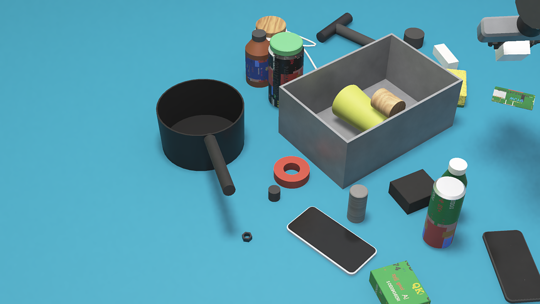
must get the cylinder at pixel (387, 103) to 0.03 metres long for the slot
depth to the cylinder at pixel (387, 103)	1.39 metres
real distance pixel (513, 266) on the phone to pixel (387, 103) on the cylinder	0.38 metres
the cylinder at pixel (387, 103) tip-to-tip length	0.06 metres
